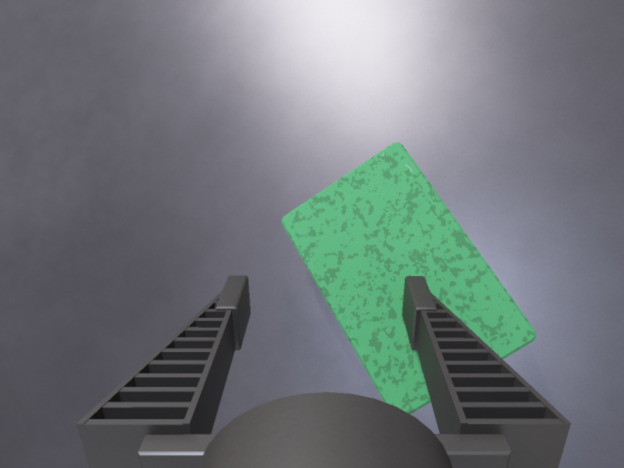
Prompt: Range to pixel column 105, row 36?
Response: 30.7 centimetres.

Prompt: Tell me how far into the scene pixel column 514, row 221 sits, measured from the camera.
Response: 21.1 centimetres.

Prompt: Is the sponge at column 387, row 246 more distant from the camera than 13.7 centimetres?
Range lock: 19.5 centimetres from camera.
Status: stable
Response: Yes.

